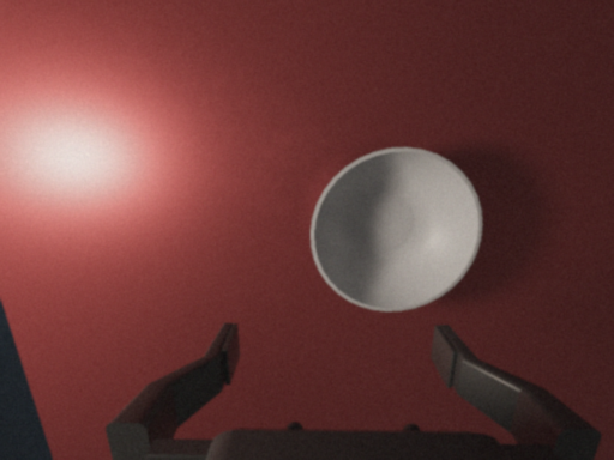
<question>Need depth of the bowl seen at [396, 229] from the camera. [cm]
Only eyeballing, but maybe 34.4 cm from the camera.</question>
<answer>Its depth is about 29.1 cm.</answer>
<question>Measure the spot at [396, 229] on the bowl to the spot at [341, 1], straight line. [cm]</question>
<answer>Around 19.9 cm.</answer>
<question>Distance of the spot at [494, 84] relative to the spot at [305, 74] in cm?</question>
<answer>16.3 cm or so.</answer>
